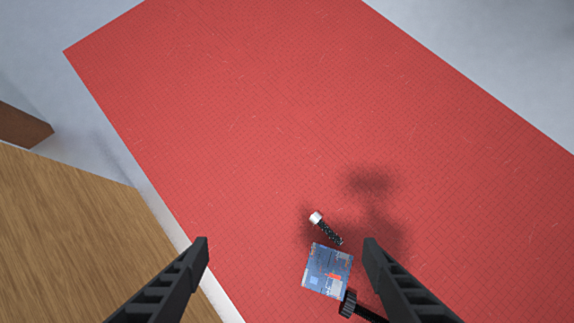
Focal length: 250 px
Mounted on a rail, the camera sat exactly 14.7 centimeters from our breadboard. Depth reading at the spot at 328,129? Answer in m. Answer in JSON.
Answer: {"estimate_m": 0.524}
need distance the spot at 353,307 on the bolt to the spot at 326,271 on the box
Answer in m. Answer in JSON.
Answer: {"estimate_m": 0.063}
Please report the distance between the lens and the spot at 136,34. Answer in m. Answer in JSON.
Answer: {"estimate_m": 0.639}
